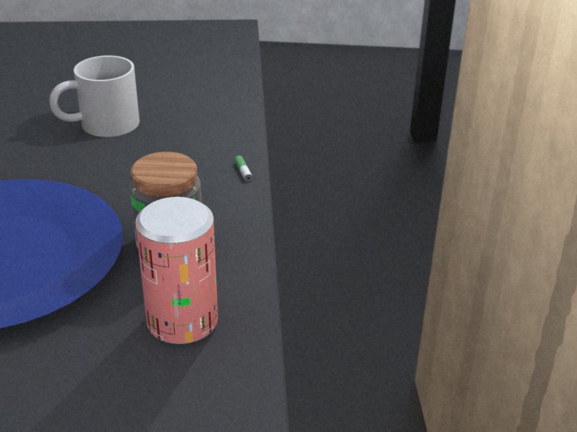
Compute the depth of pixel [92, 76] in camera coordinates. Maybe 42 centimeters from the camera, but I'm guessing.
Around 107.9 centimeters.
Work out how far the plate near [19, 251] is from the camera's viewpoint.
The depth is 85.6 centimeters.
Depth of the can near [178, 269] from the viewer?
It's 69.9 centimeters away.
